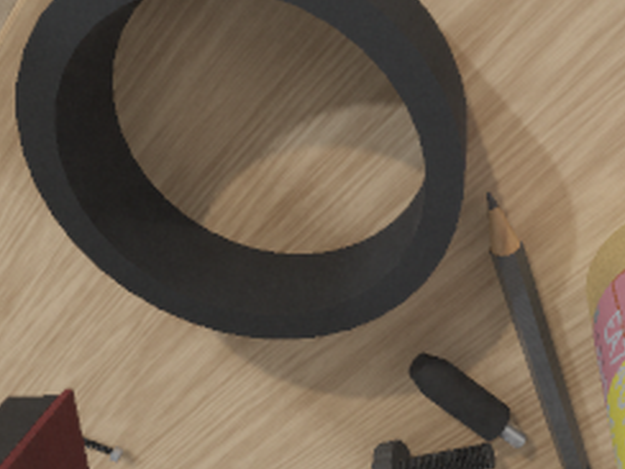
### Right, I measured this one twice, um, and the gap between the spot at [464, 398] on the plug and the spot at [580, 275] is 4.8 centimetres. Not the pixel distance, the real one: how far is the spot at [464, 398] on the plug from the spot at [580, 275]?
4.8 centimetres

